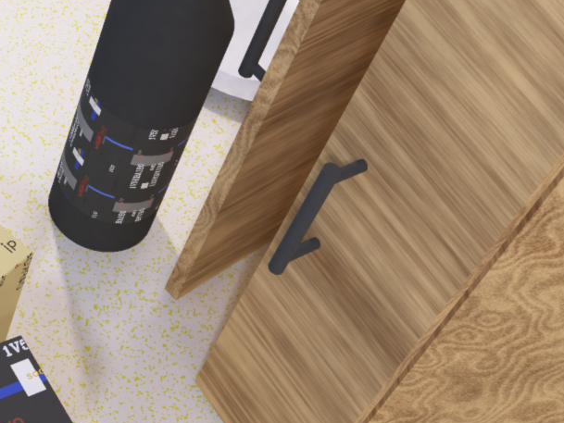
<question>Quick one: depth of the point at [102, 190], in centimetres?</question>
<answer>99</answer>
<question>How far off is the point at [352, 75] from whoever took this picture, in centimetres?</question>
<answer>93.7</answer>
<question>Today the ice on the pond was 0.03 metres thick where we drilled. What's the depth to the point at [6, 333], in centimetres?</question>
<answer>87.8</answer>
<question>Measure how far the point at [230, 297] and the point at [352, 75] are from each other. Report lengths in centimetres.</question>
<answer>23.1</answer>
